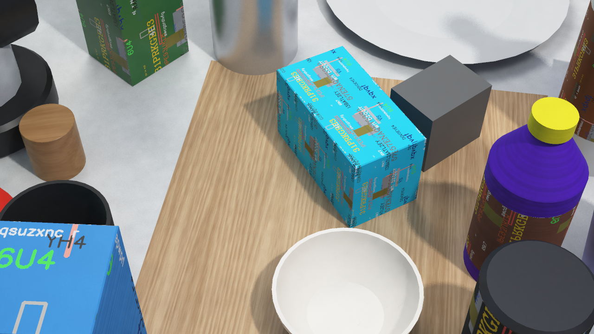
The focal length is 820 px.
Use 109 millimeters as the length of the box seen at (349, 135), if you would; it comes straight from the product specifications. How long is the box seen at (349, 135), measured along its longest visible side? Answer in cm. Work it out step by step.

Actual size ≈ 10.9 cm (as stated)
No estimate is needed, so the answer is 10.9 cm.
